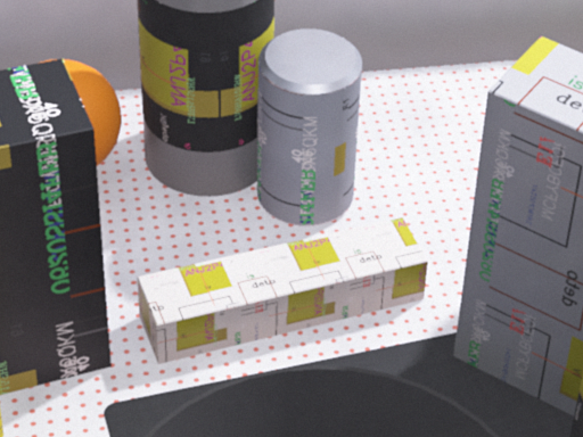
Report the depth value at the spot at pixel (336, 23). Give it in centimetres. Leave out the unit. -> 132
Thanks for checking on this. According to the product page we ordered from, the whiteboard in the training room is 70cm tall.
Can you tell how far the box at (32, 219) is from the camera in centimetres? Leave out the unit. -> 97
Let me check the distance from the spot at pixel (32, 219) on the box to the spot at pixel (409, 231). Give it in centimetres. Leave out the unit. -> 26
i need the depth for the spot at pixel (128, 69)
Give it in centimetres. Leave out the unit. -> 132
